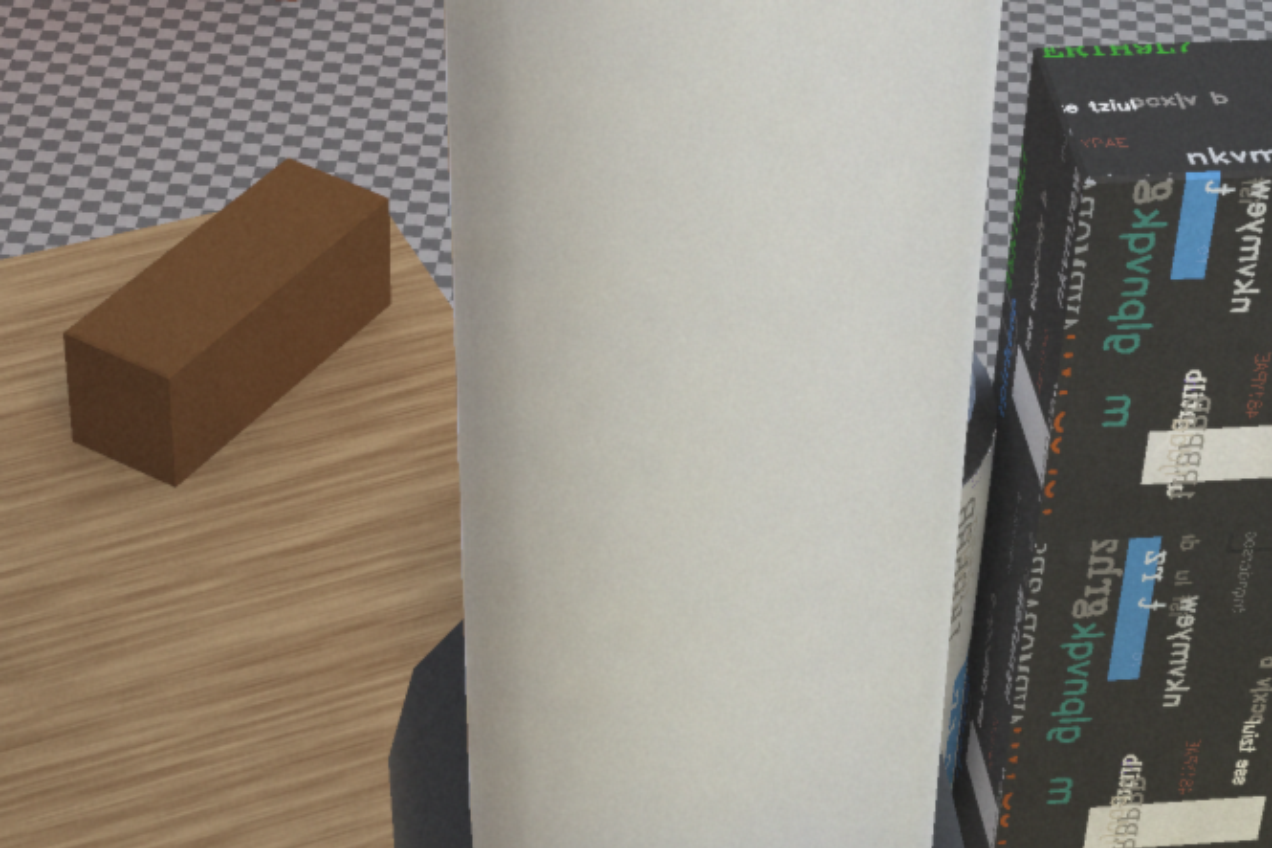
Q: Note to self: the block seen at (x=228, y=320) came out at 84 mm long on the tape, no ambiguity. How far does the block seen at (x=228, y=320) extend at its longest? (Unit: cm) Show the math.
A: Real size ≈ 8.4 cm (given)
Answer: 8.4 cm
